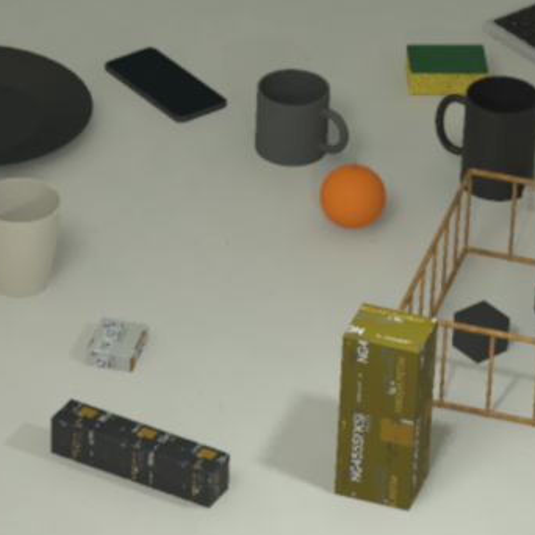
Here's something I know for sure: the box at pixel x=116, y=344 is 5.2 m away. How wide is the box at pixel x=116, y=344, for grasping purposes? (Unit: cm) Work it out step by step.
Depth ≈ 520.0 cm (given)
Edge pixels: (91, 340), (143, 349)
Size in the image = √((143 - 91)² + (349 - 340)²) = 53 px
Focal length ≈ 4390 px
Physical size = depth × size in the image / focal length = 520.0 × 53 / 4390 = 6.3 cm
